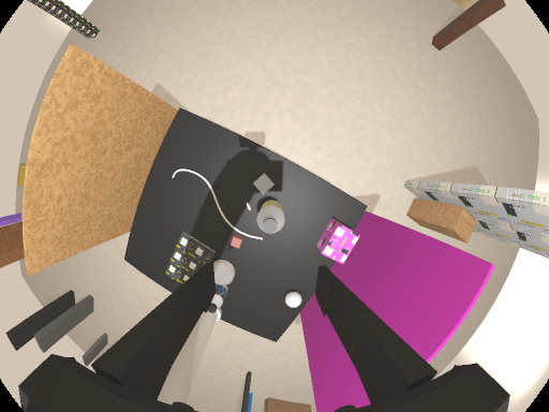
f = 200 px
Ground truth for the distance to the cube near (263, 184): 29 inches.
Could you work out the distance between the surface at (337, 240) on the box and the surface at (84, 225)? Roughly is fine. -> 45 inches
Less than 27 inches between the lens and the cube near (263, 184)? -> nope
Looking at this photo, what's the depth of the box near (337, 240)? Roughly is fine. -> 28 inches
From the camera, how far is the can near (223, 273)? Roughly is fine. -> 31 inches
